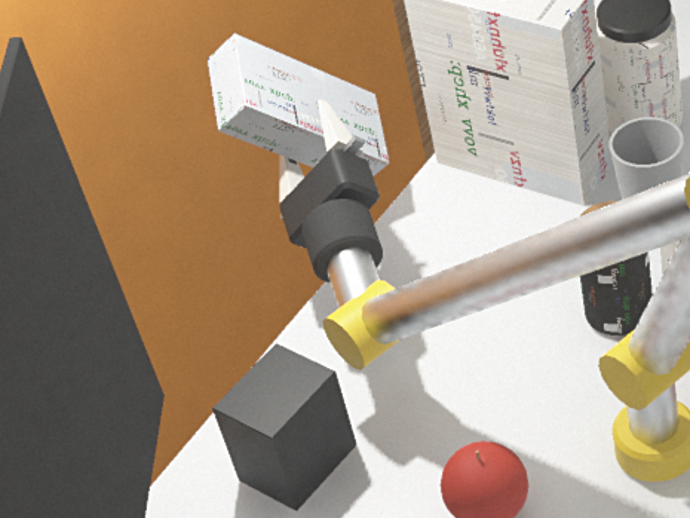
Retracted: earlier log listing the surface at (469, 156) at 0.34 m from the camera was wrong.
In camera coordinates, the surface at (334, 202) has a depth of 1.61 m.
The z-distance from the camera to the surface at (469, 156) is 1.79 m.
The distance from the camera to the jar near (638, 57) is 1.71 m.
